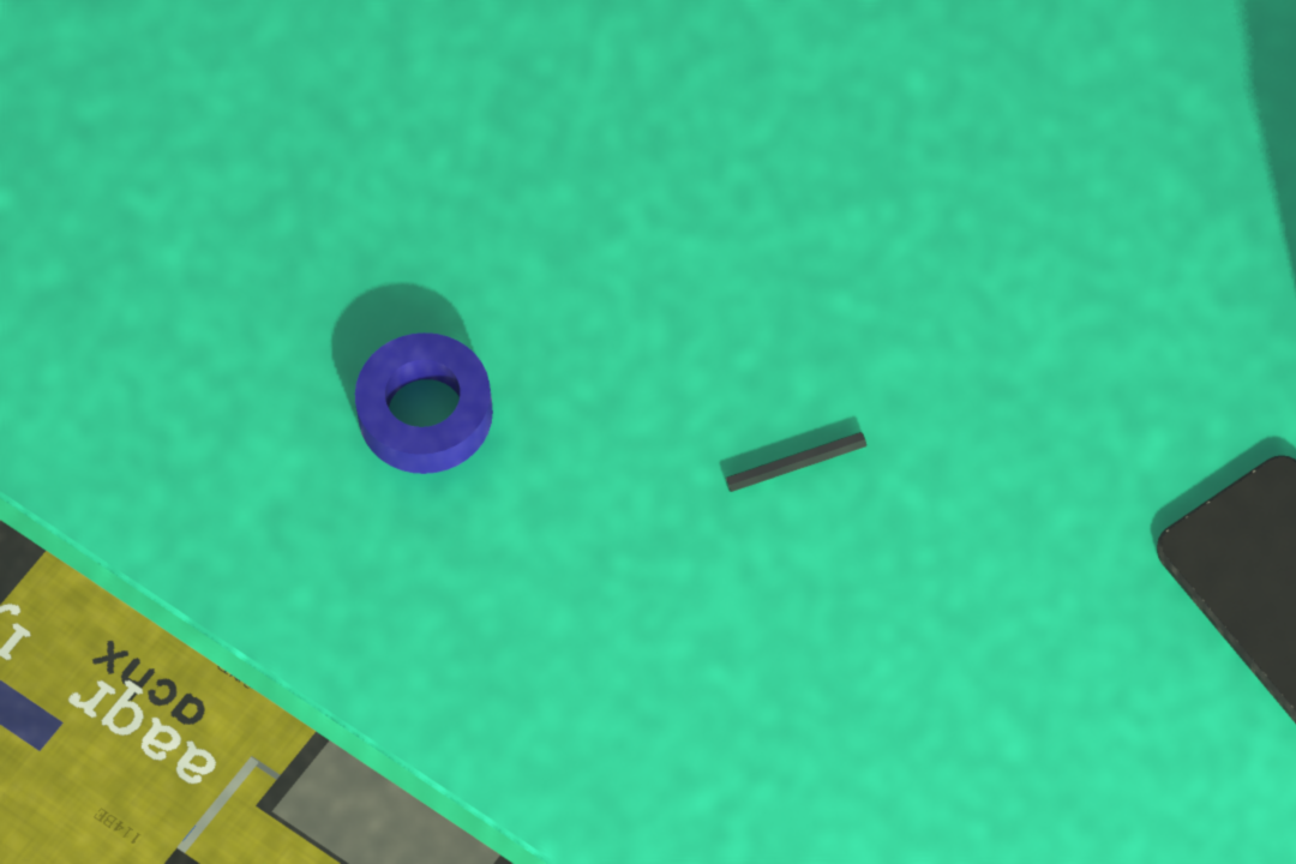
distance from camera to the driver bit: 299 cm
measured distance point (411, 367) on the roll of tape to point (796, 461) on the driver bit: 17 cm
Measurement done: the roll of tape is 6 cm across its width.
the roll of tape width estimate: 6 cm
